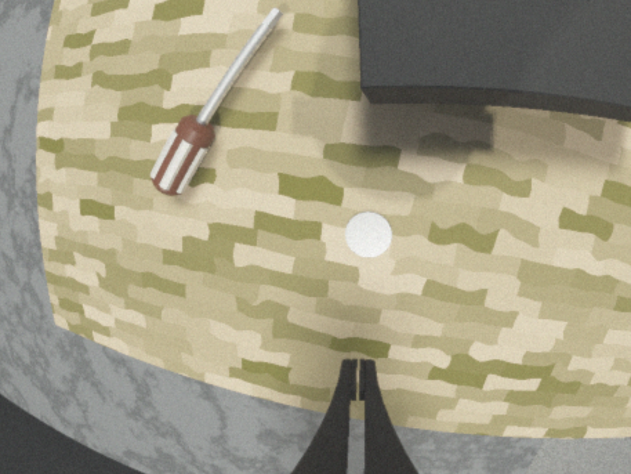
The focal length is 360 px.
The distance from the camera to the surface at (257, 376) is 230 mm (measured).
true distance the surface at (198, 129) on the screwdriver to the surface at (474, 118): 138 mm.
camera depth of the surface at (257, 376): 230 mm.
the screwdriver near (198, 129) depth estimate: 173 mm.
